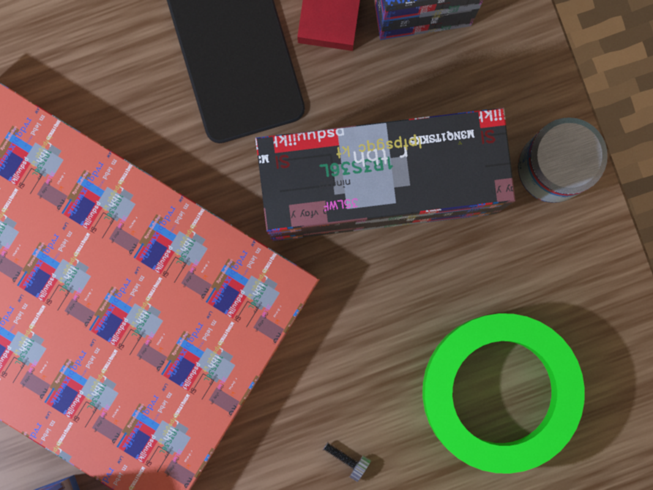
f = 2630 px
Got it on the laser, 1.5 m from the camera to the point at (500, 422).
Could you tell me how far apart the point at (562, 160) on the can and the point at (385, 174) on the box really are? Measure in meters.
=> 0.1 m.
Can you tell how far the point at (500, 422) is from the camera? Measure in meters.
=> 1.5 m.
